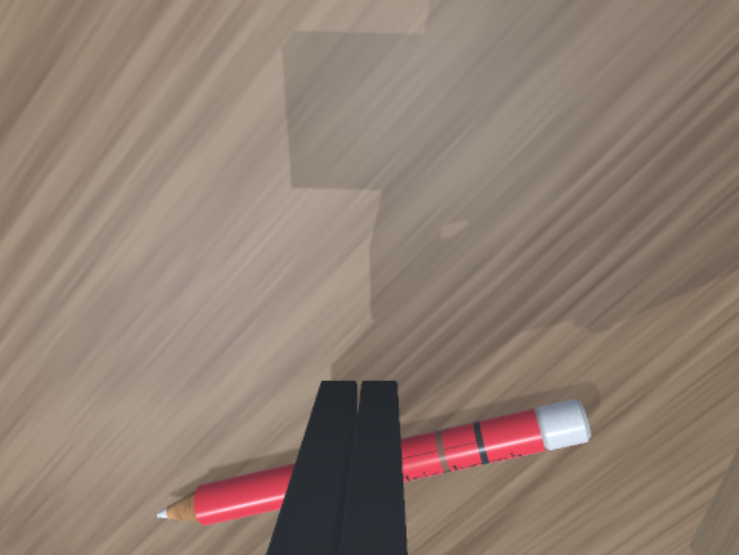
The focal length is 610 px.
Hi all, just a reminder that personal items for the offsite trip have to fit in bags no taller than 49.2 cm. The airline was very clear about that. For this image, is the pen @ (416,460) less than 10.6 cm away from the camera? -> No.
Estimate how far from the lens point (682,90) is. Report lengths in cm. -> 10.9 cm.
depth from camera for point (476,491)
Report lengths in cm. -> 14.7 cm.
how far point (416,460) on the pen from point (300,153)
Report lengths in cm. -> 7 cm.
